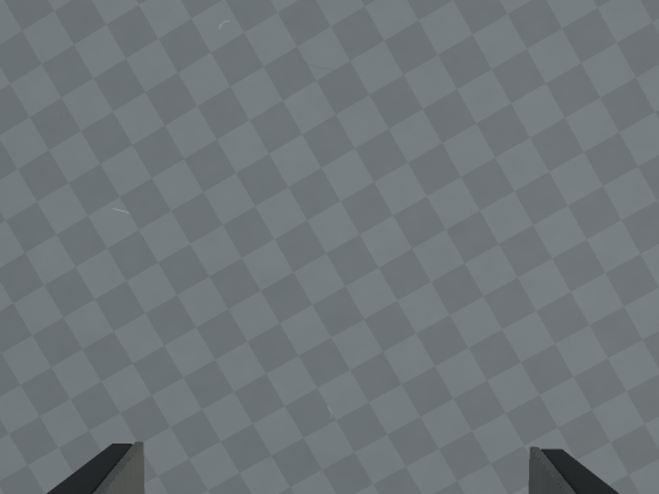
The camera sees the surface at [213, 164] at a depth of 240 millimetres.
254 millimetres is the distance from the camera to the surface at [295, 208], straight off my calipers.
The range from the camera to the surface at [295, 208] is 254 millimetres.
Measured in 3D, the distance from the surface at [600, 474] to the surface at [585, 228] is 113 millimetres.
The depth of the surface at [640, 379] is 256 millimetres.
